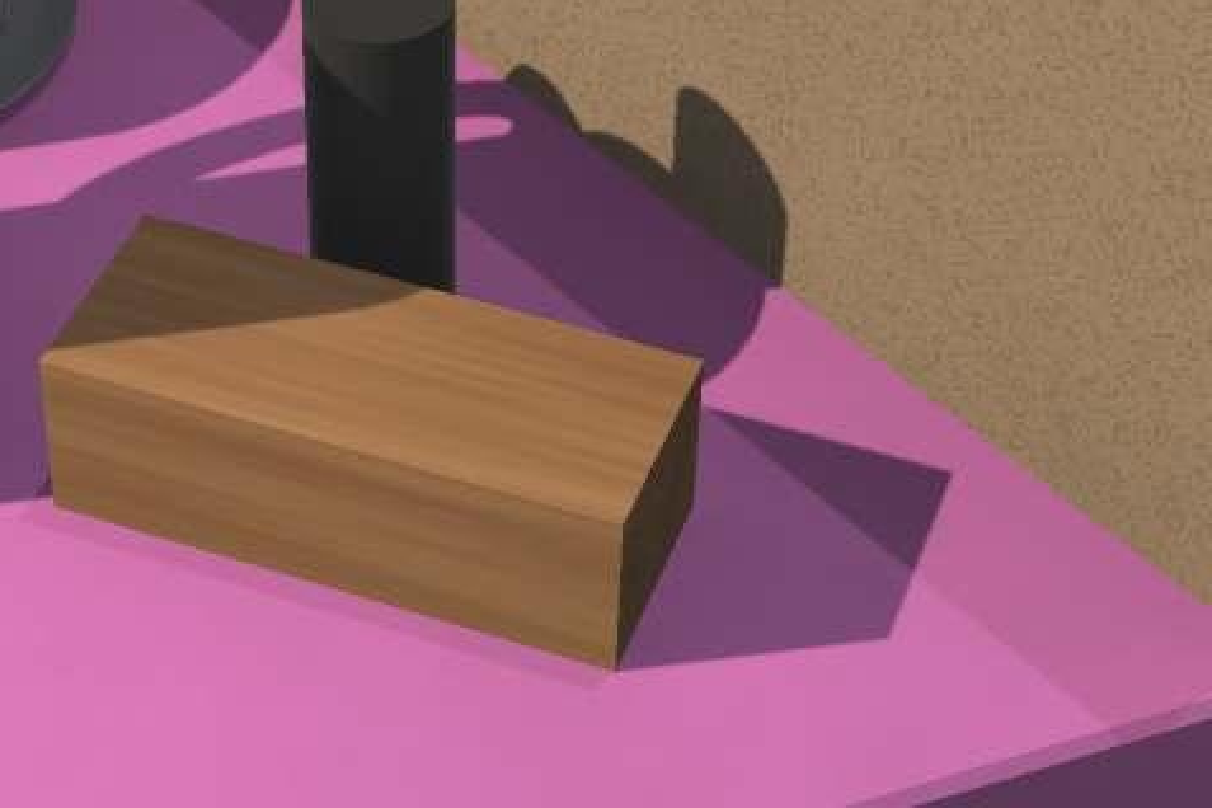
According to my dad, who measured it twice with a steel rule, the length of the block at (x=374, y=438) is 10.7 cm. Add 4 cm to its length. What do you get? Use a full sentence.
It works out to 14.7 cm.
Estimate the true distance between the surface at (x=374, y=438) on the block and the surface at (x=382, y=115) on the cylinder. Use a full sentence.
The distance from the surface at (x=374, y=438) on the block to the surface at (x=382, y=115) on the cylinder is 6.1 cm.
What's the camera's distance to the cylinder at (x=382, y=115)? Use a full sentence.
The camera sees the cylinder at (x=382, y=115) at a depth of 54.2 cm.
